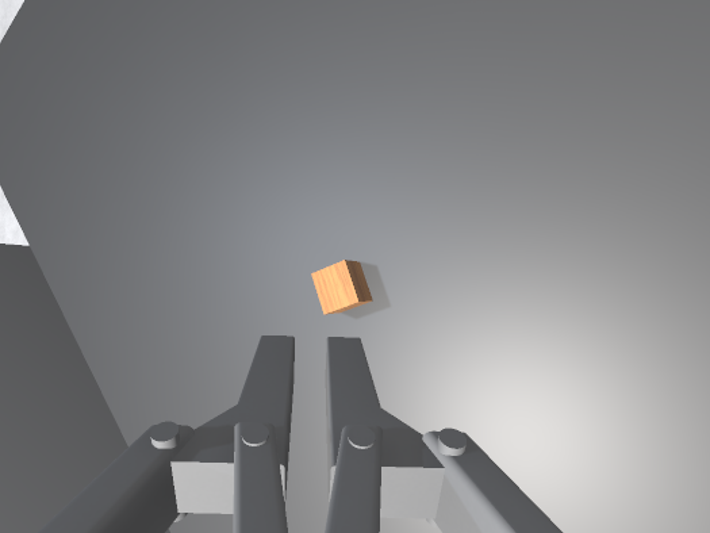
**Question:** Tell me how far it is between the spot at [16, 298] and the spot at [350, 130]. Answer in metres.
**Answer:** 0.681 m.

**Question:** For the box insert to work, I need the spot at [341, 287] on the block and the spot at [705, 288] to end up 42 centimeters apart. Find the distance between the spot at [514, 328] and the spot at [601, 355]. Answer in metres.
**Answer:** 0.046 m.

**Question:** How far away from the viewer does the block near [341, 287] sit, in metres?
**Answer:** 0.31 m.

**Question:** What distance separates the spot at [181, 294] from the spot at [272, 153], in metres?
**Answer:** 0.145 m.

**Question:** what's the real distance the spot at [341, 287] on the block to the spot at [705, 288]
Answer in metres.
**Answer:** 0.195 m.

